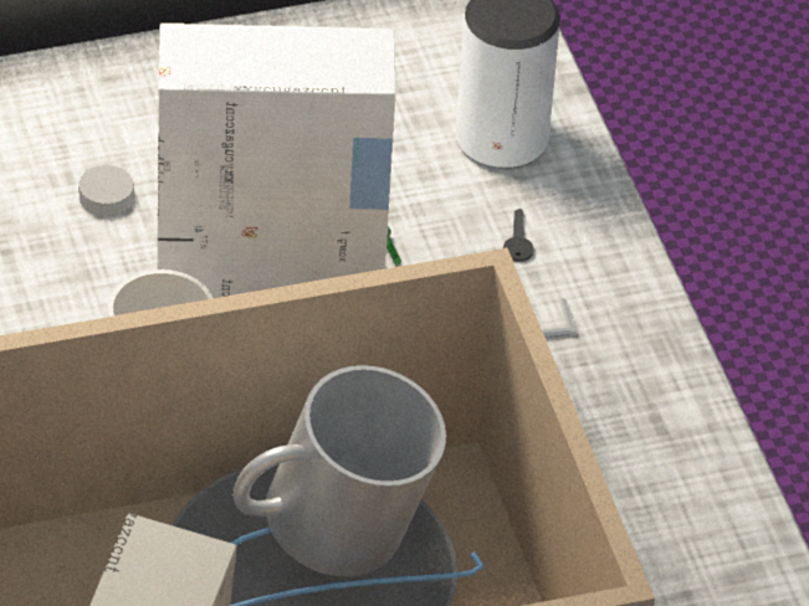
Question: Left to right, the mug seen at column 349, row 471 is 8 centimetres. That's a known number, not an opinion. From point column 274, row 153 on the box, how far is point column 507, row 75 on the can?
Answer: 20 centimetres

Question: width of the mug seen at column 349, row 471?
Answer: 8 centimetres

